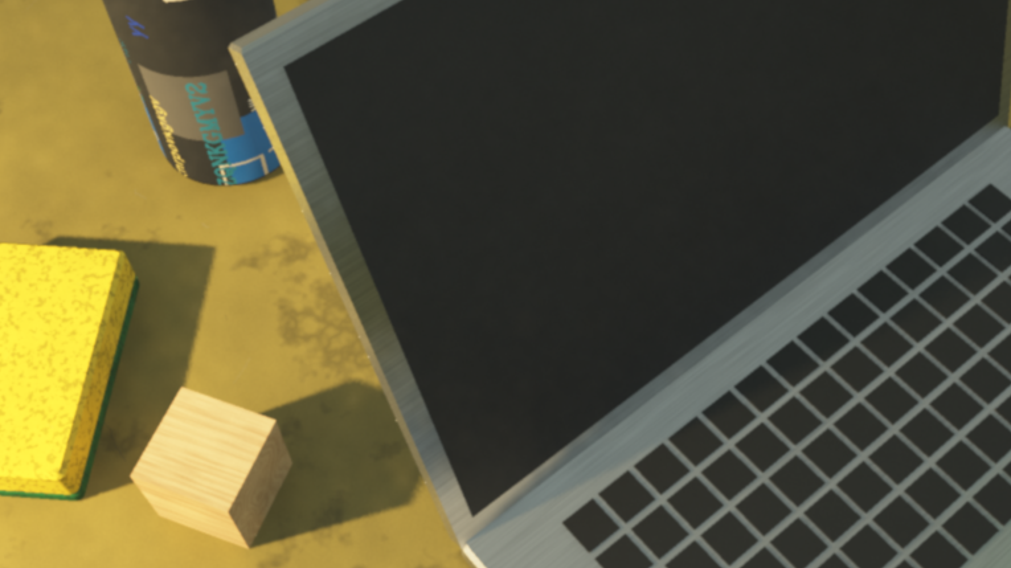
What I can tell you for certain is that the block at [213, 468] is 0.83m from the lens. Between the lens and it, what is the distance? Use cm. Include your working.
Depth ≈ 83.0 cm (as stated)
Answer: 83.0 cm
